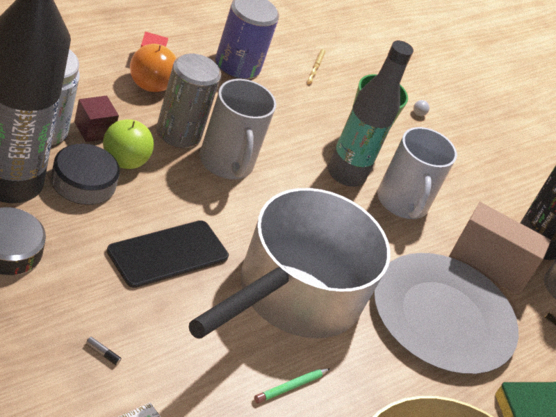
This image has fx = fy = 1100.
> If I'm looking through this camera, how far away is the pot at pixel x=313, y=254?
Roughly 146 cm from the viewpoint.
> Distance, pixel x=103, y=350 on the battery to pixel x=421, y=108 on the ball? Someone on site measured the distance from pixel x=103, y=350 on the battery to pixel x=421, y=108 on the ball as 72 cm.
It's 72 cm.
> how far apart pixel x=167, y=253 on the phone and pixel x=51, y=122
22 cm
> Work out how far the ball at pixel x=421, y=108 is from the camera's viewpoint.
Depth: 174 cm.
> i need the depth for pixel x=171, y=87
That's 149 cm.
